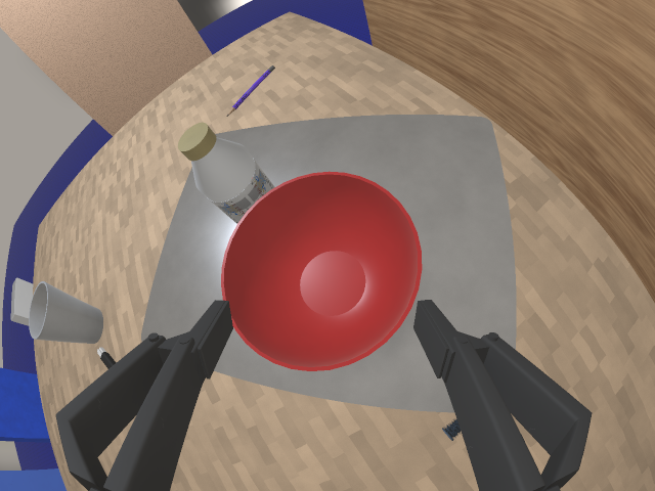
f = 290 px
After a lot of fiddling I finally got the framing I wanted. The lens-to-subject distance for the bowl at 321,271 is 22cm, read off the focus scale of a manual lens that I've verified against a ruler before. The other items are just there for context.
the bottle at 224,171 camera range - 17cm
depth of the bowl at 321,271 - 22cm
